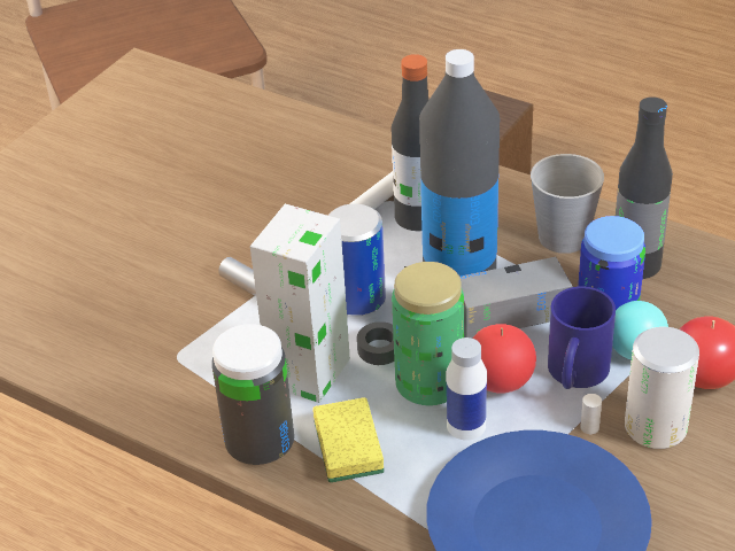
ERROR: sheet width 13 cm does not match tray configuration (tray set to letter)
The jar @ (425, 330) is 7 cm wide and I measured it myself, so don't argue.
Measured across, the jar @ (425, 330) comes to 7 cm.
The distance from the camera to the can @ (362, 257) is 152 cm.
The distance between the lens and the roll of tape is 155 cm.
